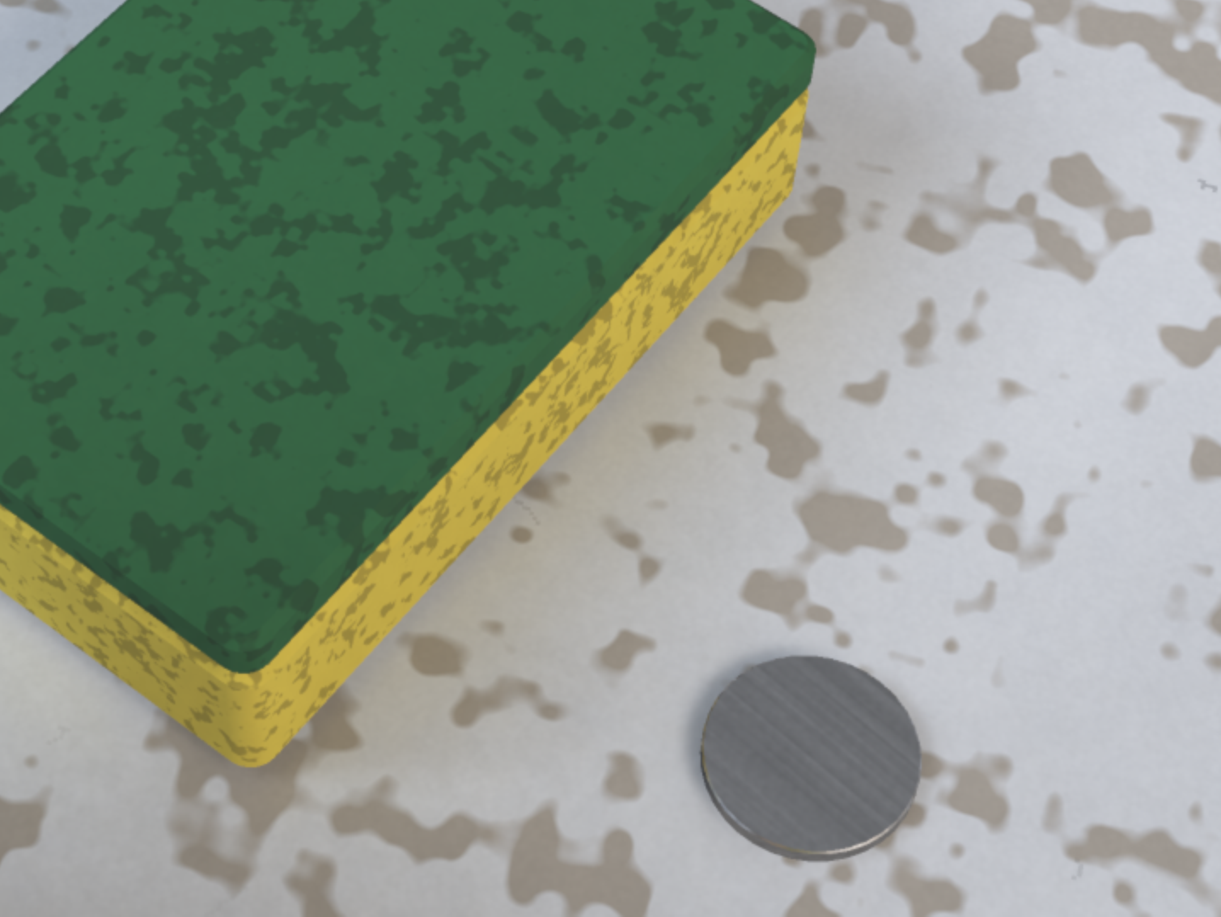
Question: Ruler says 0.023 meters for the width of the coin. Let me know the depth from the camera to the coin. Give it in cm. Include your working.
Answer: Physical span = 2.3 cm (from the question)
Edge pixels: (701, 757), (920, 757)
Span in pixels = 920 - 701 = 219 px
Focal length ~ 3250 px
Distance = focal length * physical span / span in pixels = 3250 * 2.3 / 219 = 34.1 cm
